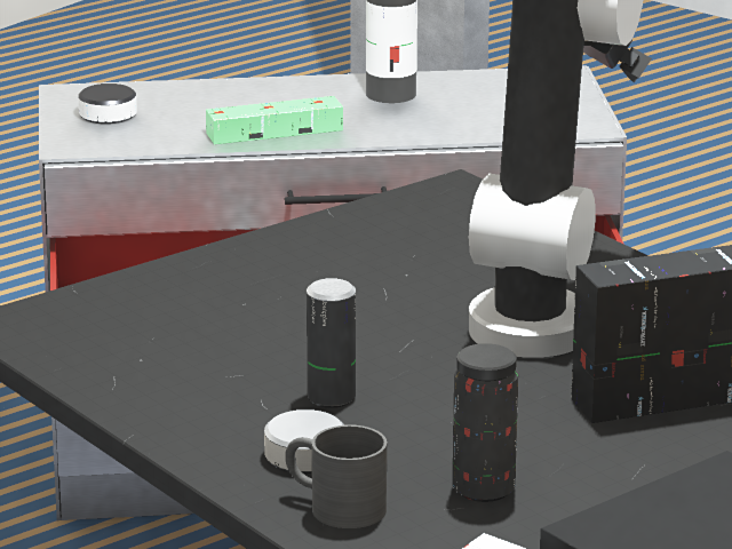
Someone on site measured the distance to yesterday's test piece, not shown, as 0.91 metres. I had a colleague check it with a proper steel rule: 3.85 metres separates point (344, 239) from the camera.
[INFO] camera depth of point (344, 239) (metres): 3.85
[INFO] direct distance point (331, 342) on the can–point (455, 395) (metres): 0.26
